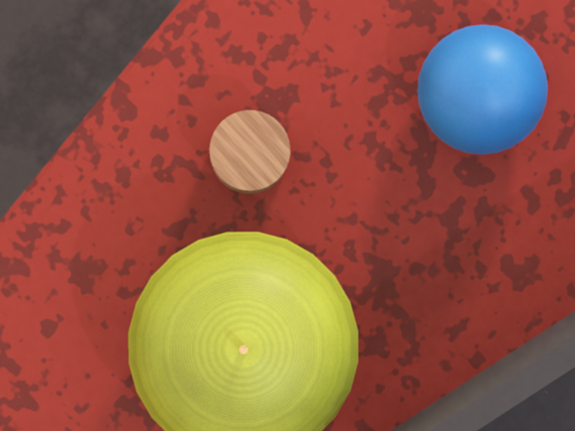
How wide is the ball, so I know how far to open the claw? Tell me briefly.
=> Around 4.2 centimeters across.
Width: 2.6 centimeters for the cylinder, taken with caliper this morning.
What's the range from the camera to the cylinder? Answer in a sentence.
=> The camera is 76.8 centimeters from the cylinder.
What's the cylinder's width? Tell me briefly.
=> Based on your figure, 2.6 centimeters.
